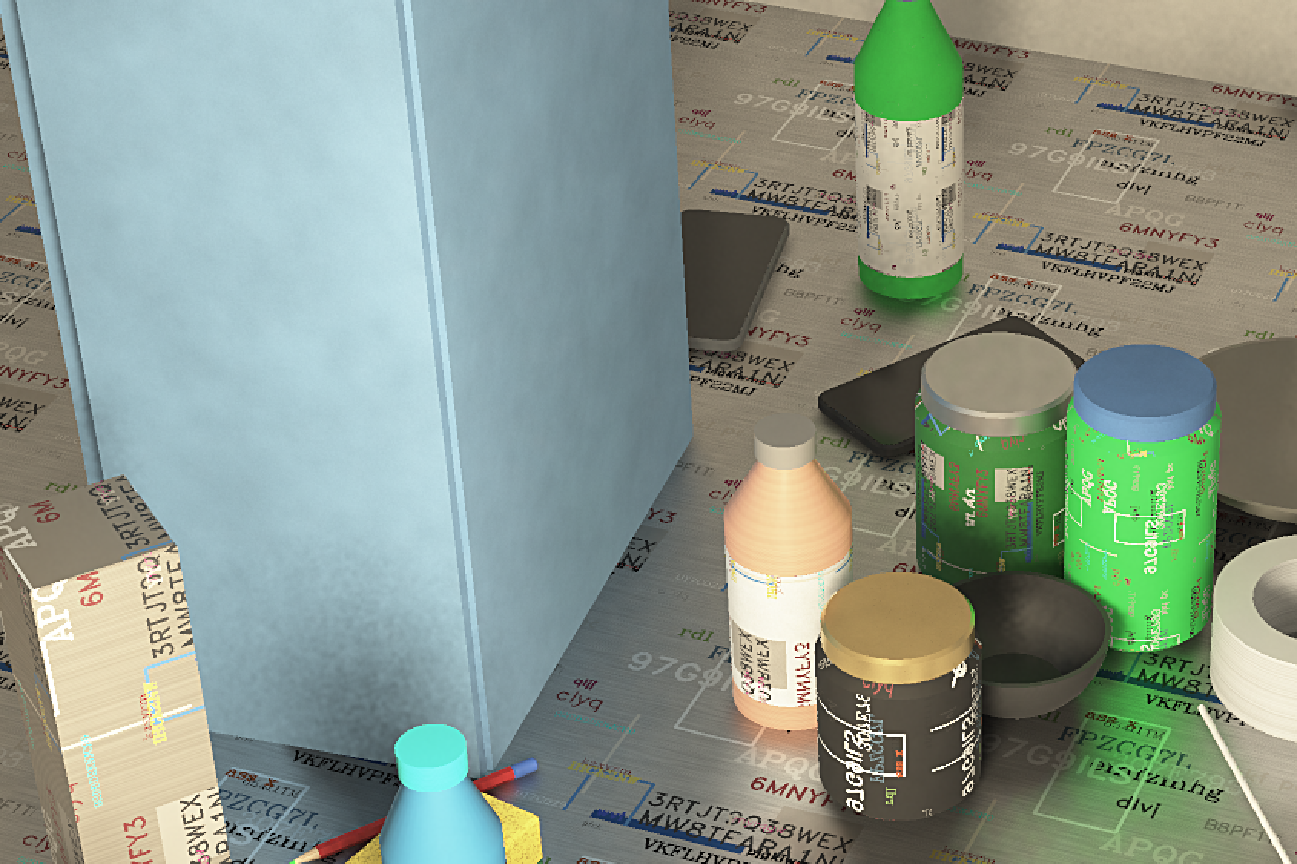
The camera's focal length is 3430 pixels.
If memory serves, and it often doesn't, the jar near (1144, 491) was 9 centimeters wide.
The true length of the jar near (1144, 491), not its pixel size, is 16 centimeters.
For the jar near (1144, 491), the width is 8 centimeters.
